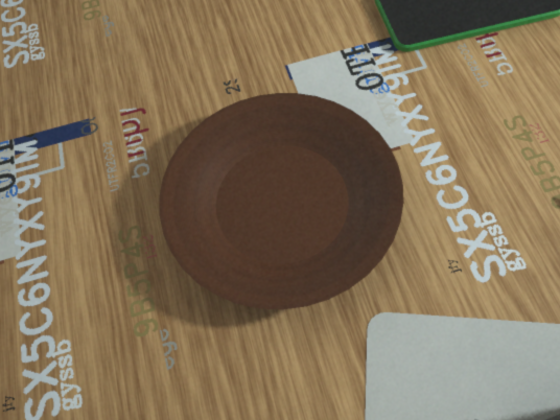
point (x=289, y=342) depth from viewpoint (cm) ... 36
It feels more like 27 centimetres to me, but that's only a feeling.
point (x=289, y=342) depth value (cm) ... 36
